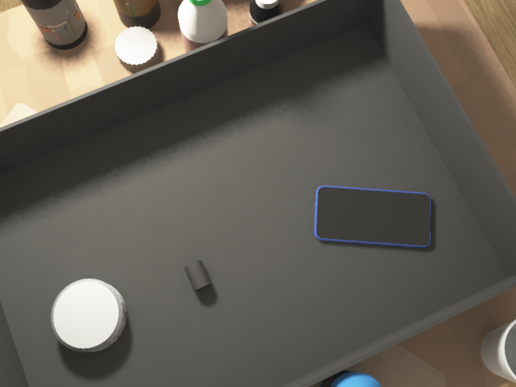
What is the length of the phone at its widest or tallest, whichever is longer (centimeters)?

14.8

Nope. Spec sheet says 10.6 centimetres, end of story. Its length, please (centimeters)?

10.6

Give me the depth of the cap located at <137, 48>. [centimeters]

62.4

